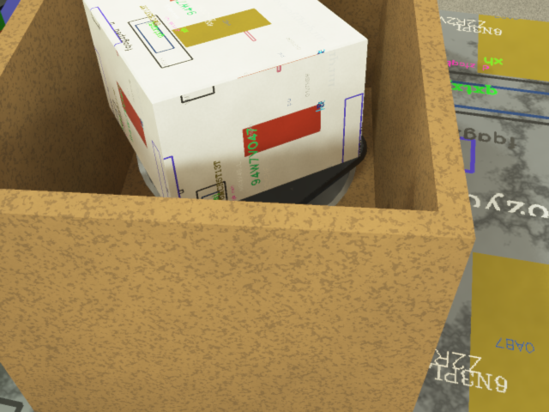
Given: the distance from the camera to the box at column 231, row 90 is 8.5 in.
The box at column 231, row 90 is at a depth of 8.5 in.
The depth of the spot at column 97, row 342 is 9.9 in.
